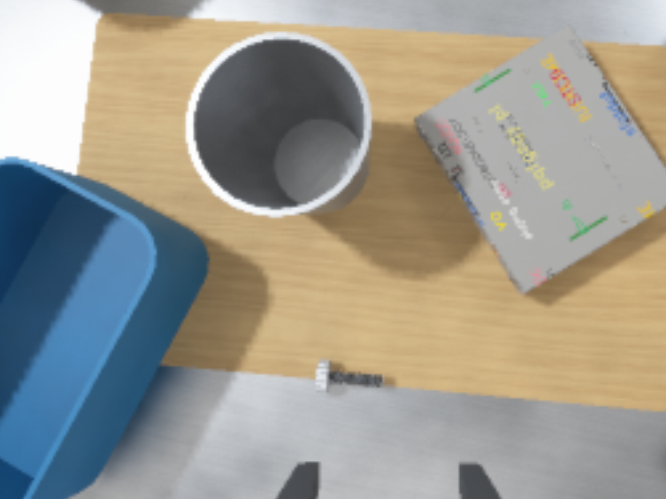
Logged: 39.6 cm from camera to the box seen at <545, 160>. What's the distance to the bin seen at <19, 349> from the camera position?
Around 46.6 cm.

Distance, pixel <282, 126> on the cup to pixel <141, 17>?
Around 12 cm.

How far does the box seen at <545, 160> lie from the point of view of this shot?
39.6 cm.

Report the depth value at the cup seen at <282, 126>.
Around 43.5 cm.

